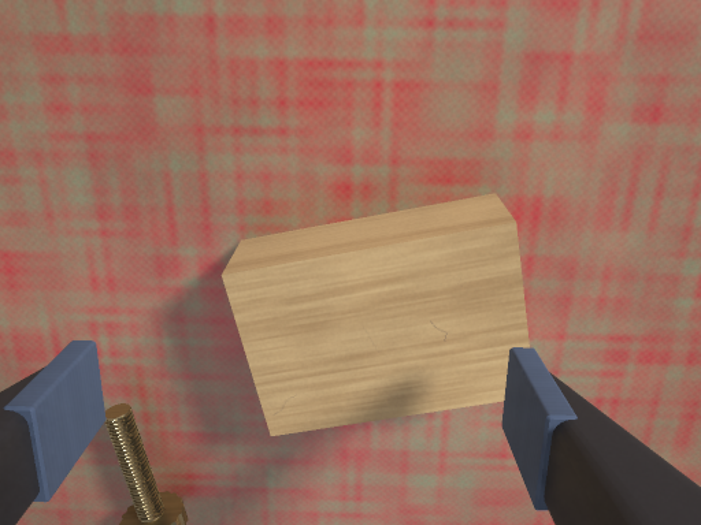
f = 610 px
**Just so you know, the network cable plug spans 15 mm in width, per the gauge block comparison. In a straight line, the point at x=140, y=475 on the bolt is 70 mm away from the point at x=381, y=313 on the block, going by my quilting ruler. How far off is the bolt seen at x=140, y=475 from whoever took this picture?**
136 mm.

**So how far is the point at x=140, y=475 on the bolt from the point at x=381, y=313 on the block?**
70 mm.

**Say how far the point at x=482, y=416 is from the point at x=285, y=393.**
49 mm.

